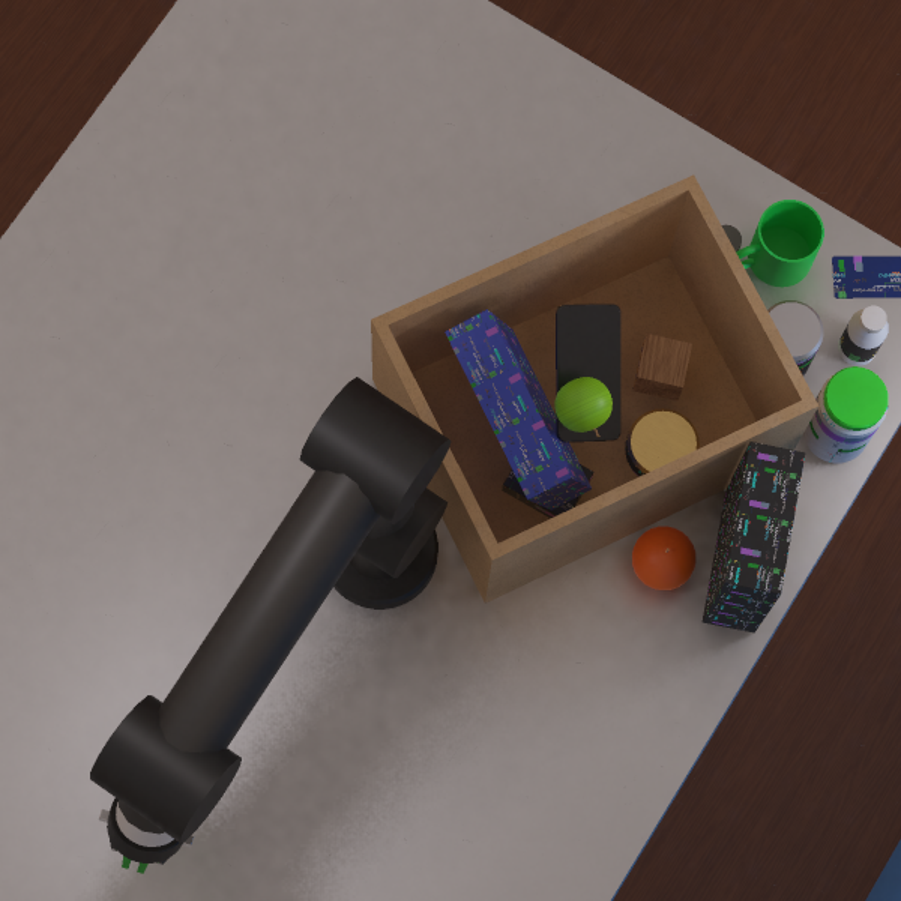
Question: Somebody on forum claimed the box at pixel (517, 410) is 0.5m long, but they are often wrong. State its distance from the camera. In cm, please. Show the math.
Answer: True size ~ 24.0 cm
Edges: (471, 316), (564, 504)
Apparent size = sqrt((564 - 471)**2 + (504 - 316)**2) = 210 px
Focal length ~ 2530 px
Distance from the camera = focal length * true size / apparent size = 2530 * 24.0 / 210 = 289.1 cm
